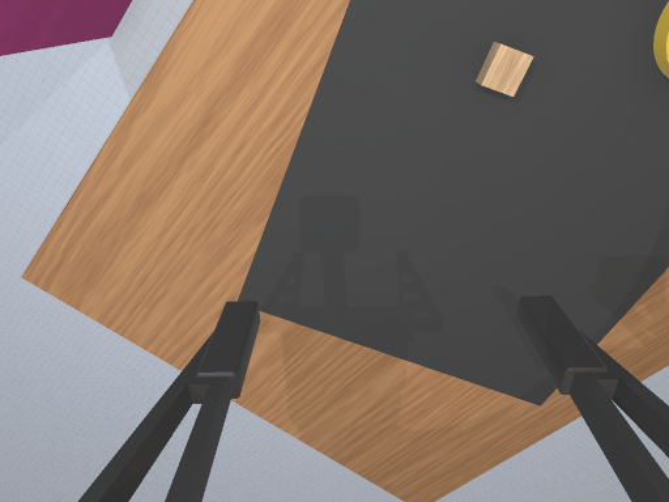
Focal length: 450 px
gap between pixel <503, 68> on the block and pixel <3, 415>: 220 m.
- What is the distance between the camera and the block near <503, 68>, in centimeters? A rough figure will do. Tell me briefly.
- Roughly 36 centimeters from the viewpoint.
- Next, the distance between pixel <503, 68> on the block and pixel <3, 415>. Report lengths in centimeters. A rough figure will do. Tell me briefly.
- That 220 m doesn't fit this picture. I'd estimate 220 centimeters.
